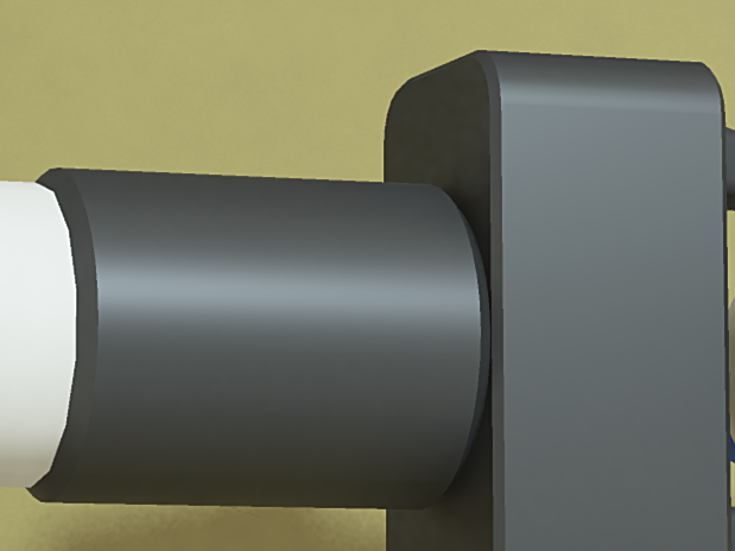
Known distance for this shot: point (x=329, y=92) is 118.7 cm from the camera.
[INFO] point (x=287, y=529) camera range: 113.7 cm
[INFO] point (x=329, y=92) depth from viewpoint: 118.7 cm
